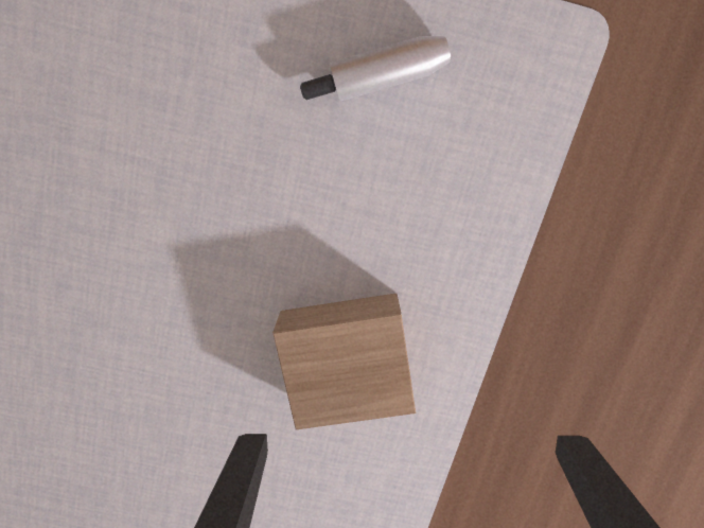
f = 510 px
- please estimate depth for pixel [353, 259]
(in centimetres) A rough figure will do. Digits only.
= 19
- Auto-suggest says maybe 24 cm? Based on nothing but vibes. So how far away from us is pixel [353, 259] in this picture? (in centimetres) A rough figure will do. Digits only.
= 19
